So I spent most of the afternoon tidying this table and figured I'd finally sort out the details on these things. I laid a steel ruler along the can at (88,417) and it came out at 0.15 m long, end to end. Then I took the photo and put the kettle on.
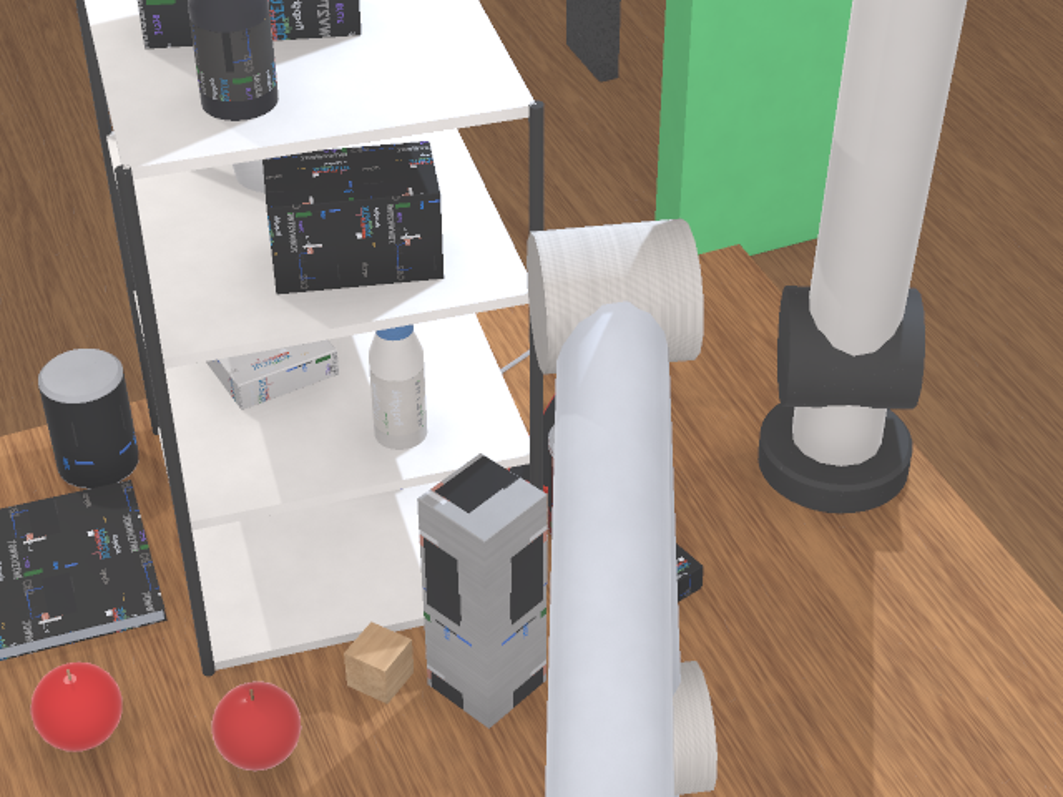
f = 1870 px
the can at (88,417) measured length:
0.15 m
